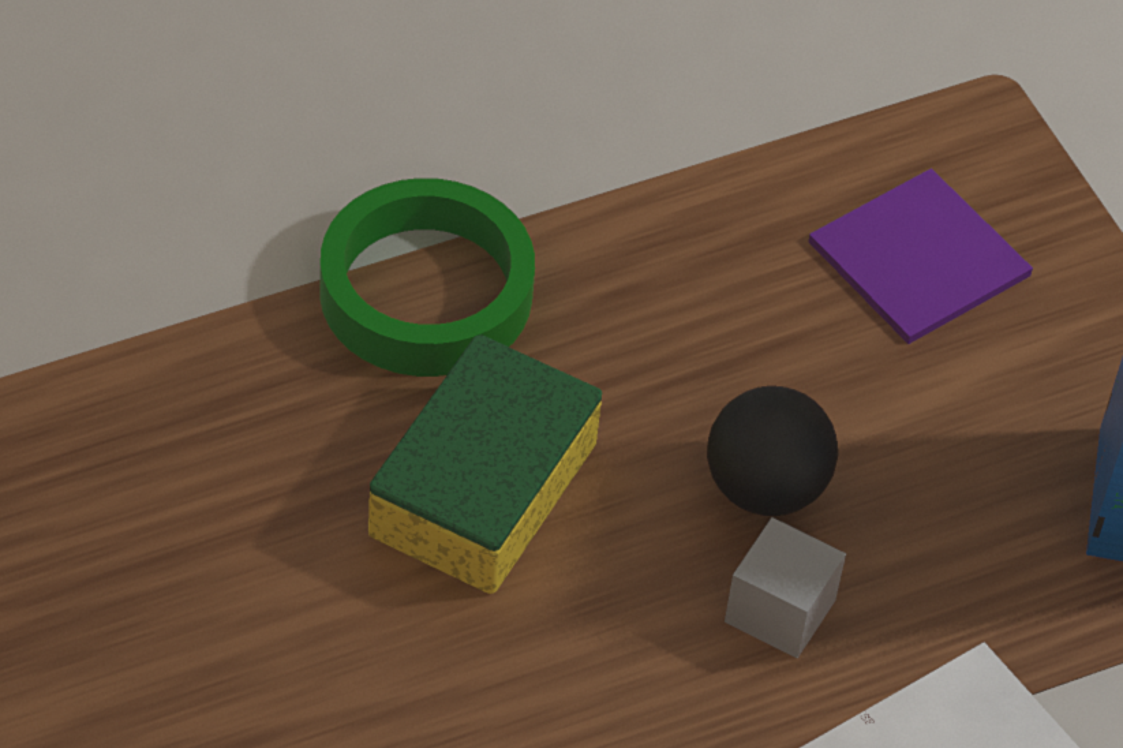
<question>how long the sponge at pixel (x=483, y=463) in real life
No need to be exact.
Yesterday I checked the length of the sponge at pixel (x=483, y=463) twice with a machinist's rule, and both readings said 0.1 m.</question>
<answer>Using the given value, 0.1 m.</answer>
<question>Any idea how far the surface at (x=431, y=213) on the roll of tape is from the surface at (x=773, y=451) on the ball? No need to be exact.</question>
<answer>It comes to 0.2 m.</answer>
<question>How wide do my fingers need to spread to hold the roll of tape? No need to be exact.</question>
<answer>0.1 m</answer>
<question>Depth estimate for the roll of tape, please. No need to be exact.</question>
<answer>The depth is 1.6 m.</answer>
